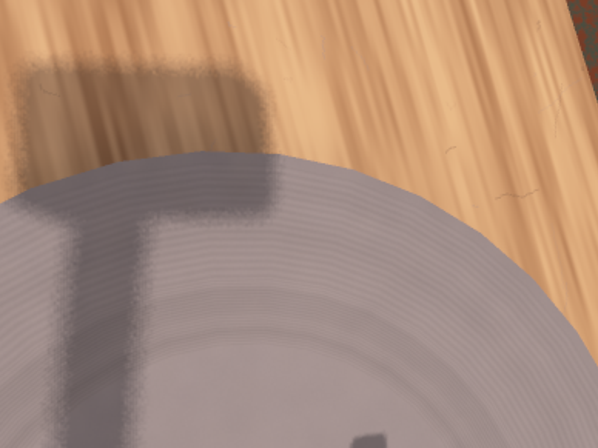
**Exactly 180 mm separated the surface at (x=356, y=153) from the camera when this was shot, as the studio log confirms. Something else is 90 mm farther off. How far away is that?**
270 mm.

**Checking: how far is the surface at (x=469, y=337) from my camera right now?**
Around 167 mm.

